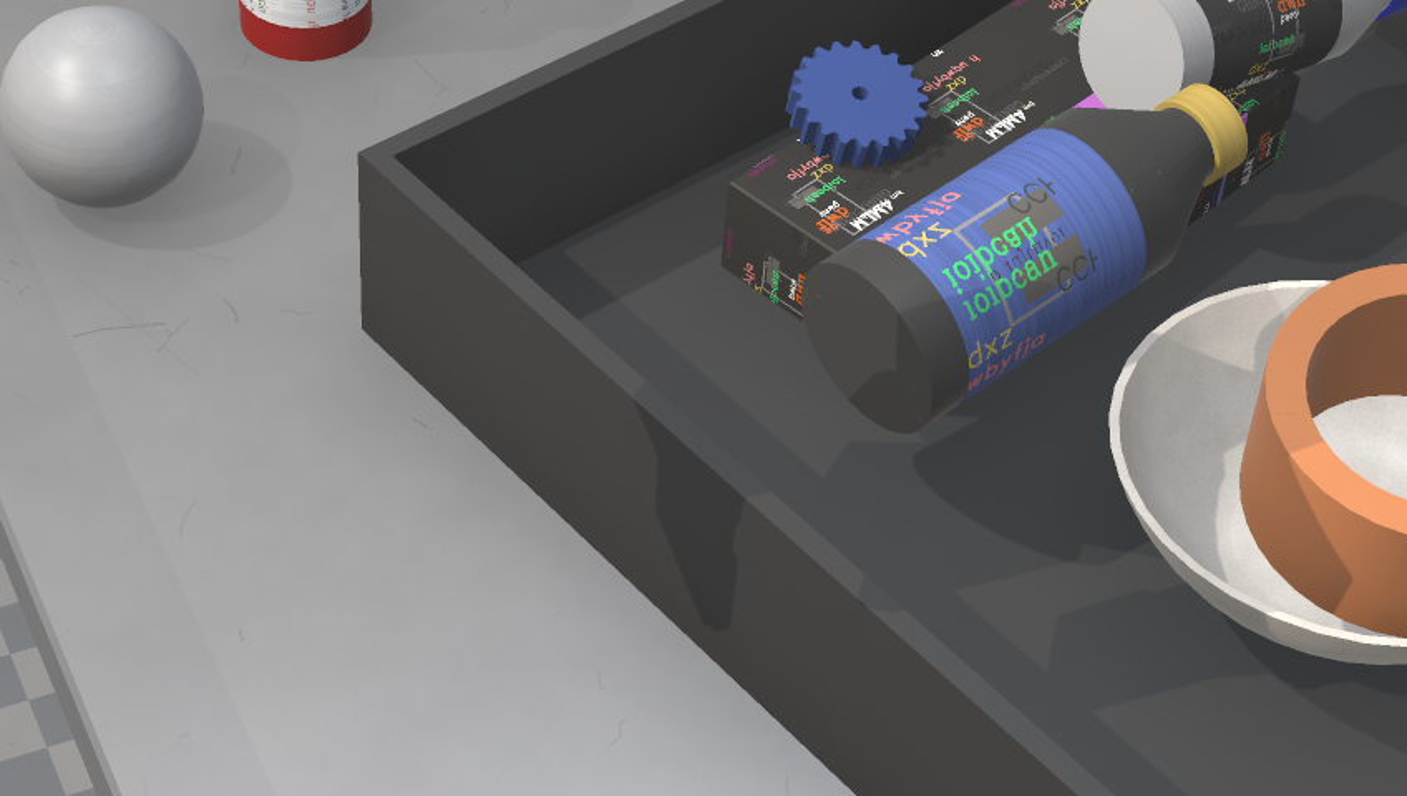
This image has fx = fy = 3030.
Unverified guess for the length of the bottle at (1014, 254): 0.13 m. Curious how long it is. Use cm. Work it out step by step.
Distance: about 93.4 cm
Opposite edges: (827, 373), (1235, 108)
Size in the image = sqrt((1235 - 827)^2 + (373 - 108)^2) = 487 px
Physical size = distance * size in the image / focal length = 93.4 * 487 / 3030 = 15.0 cm
